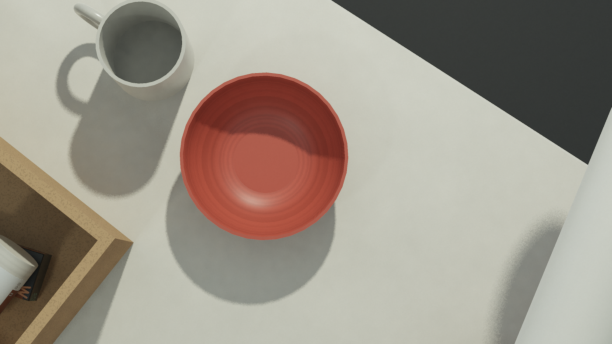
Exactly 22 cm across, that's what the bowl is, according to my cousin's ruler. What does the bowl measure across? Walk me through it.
Real span ≈ 22.0 cm (from the question)
There's nothing to calculate: the width is 22.0 cm.
